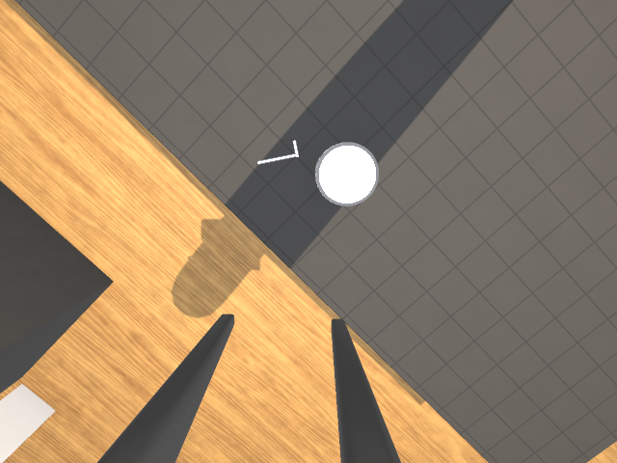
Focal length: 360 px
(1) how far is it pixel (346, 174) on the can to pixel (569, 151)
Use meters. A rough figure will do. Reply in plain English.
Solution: The straight-line distance between pixel (346, 174) on the can and pixel (569, 151) is 0.35 meters.
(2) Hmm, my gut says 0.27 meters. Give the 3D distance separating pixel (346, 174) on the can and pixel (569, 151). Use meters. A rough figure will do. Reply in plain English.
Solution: A straight line from pixel (346, 174) on the can to pixel (569, 151) would be 0.35 meters long.
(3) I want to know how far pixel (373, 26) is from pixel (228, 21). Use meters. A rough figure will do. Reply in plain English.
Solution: In the real scene, pixel (373, 26) and pixel (228, 21) are separated by 0.2 meters, point to point.
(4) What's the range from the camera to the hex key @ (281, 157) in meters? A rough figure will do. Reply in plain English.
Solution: The distance between the lens and the hex key @ (281, 157) is 0.52 meters.
